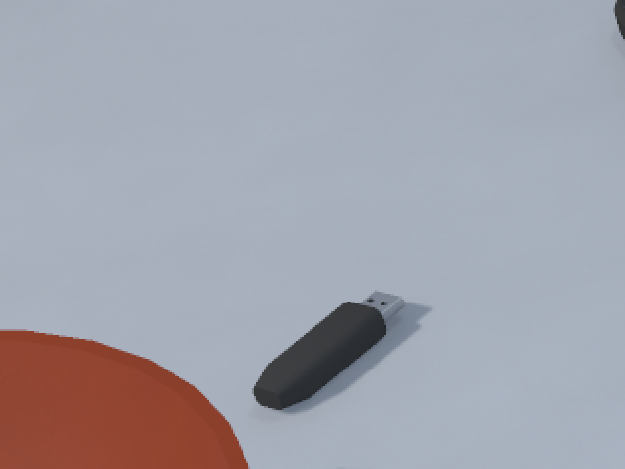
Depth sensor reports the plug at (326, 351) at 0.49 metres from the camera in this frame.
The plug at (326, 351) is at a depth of 0.49 metres.
